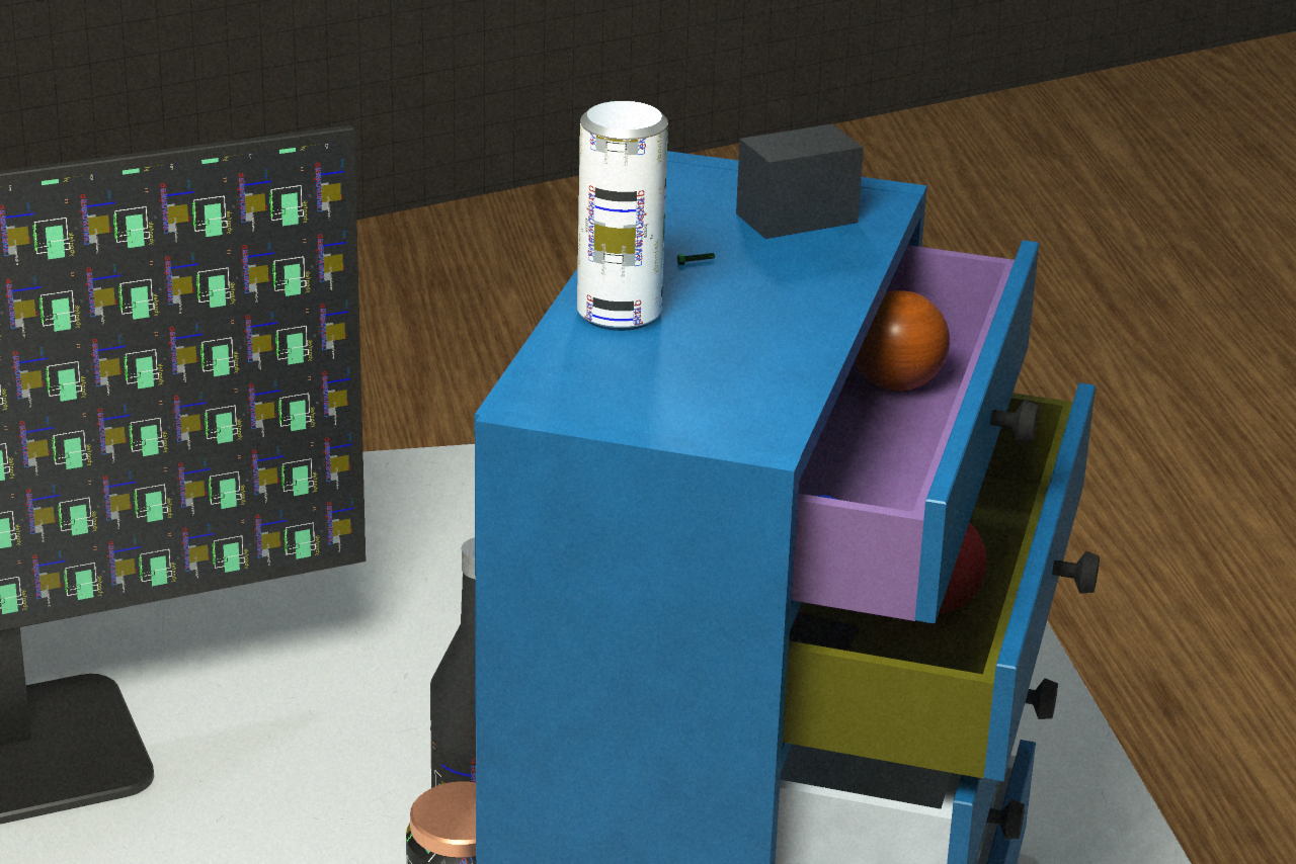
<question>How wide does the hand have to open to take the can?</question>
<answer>5 centimetres.</answer>
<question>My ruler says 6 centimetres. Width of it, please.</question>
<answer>6 centimetres.</answer>
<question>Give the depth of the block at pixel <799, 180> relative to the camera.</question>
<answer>205 centimetres.</answer>
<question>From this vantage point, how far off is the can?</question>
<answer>187 centimetres.</answer>
